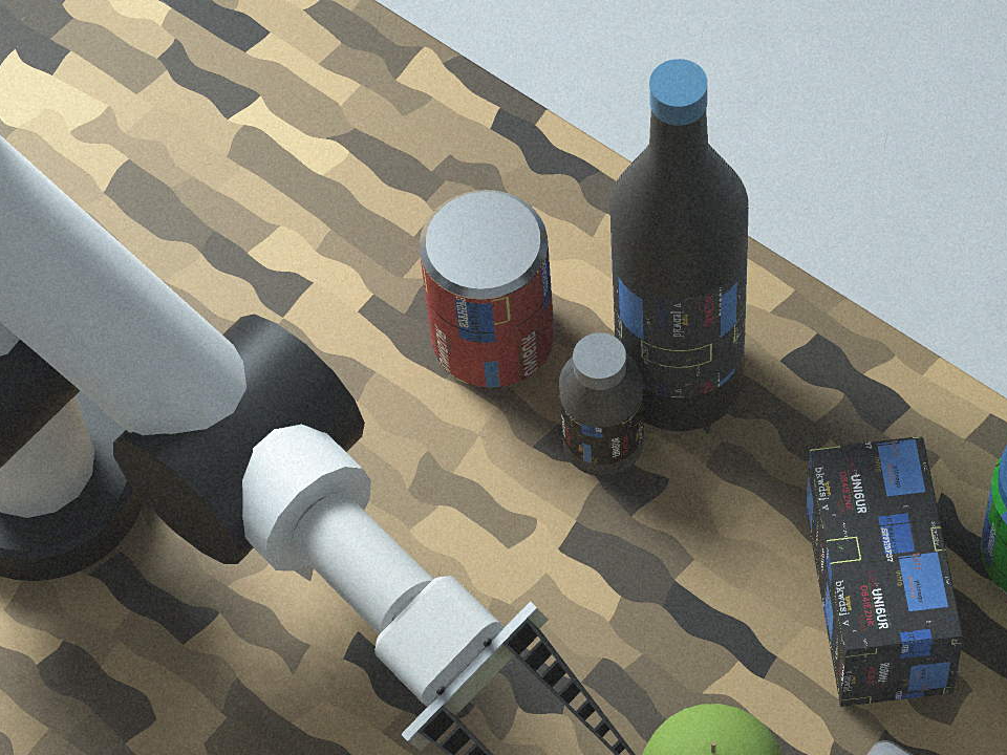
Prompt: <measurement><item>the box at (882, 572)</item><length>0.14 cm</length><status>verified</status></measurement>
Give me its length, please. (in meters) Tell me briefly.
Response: Roughly 0.14 m. The 0.14 cm figure must have the wrong number or unit.

